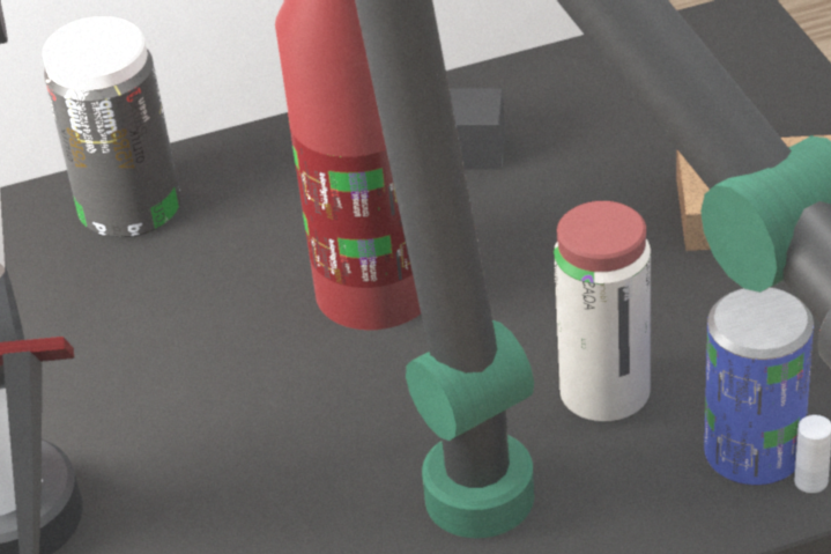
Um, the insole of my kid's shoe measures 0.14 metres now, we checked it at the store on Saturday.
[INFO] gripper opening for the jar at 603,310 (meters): 0.06
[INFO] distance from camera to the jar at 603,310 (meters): 1.35
